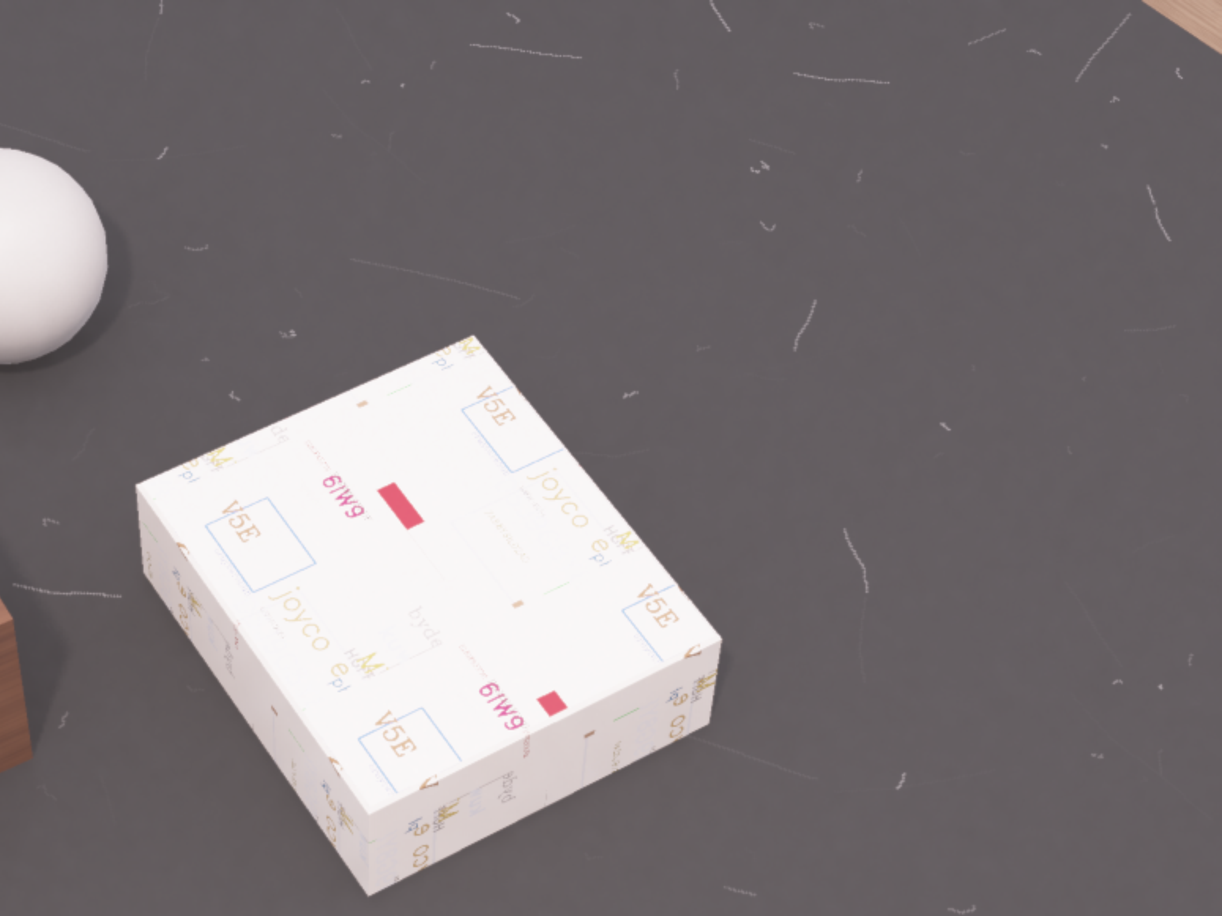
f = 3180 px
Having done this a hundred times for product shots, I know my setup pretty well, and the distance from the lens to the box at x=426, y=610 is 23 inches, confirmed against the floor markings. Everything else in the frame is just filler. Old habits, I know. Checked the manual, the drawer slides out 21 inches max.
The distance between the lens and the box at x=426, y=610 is 23 inches.
